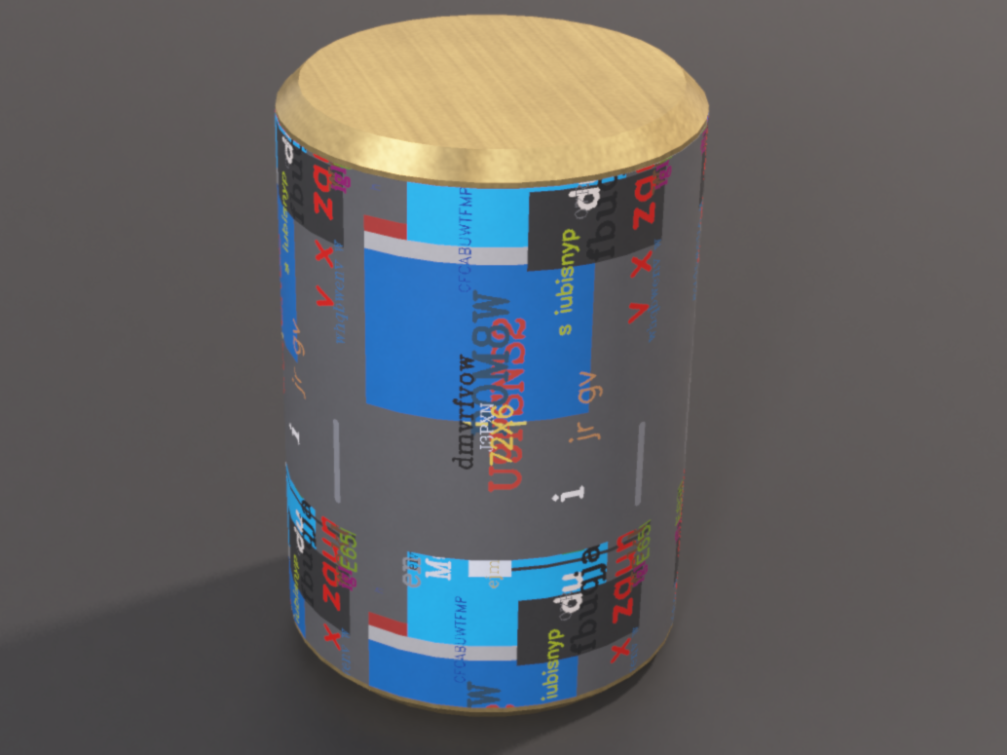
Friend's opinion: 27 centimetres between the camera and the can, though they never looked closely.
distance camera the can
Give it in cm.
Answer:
About 35.2 centimetres
